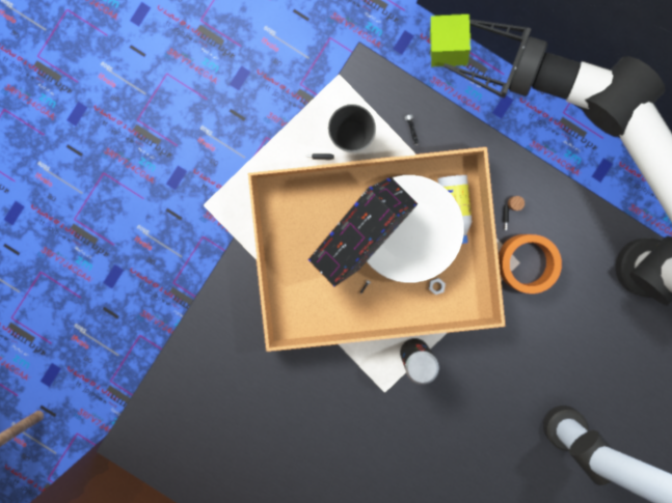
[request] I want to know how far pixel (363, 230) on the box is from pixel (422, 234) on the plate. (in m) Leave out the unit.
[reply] 0.17
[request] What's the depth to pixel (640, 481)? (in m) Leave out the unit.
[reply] 0.925
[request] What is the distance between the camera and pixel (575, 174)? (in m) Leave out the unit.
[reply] 1.909
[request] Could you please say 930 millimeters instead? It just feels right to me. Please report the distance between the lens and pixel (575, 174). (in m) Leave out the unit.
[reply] 1.909
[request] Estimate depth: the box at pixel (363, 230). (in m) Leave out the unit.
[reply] 1.074
